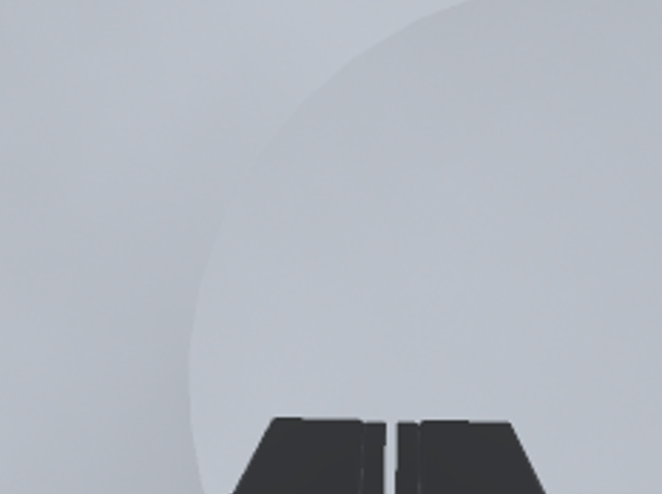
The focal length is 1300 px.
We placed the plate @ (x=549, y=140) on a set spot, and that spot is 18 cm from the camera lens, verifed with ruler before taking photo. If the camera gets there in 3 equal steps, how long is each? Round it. 6 cm
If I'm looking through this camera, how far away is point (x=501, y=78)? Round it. approximately 18 cm
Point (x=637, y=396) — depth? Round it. approximately 18 cm
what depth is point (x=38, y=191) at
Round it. approximately 19 cm
